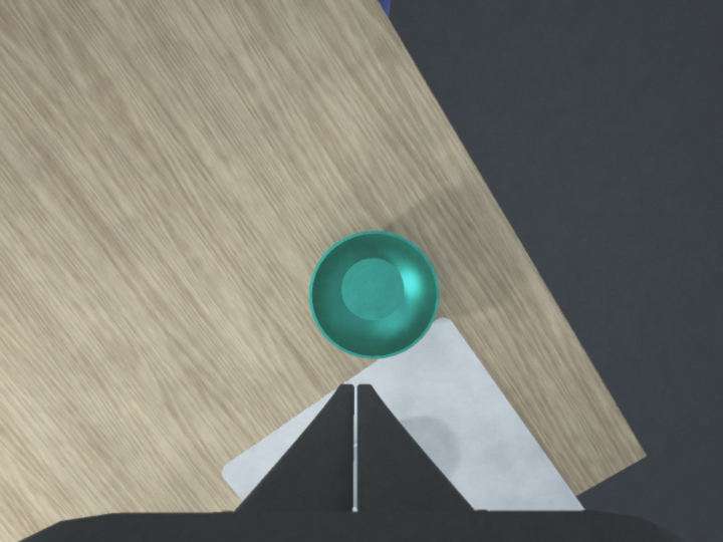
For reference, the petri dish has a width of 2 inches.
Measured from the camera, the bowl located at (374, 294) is 14.3 inches away.
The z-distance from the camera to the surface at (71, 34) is 13.2 inches.
